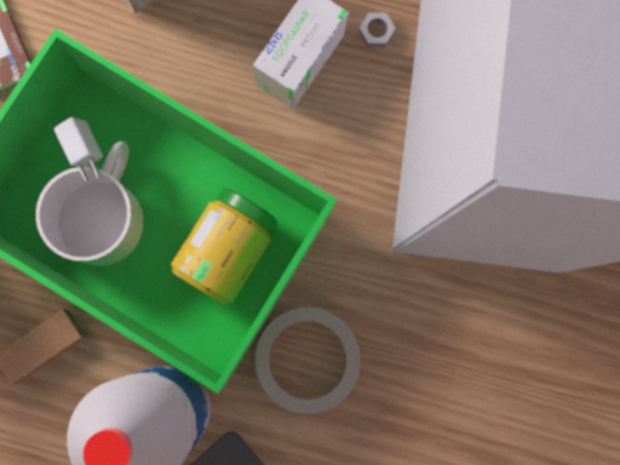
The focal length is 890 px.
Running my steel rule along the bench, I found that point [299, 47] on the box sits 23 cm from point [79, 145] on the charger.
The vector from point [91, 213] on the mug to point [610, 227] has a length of 53 cm.
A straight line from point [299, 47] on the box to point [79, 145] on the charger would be 23 cm long.
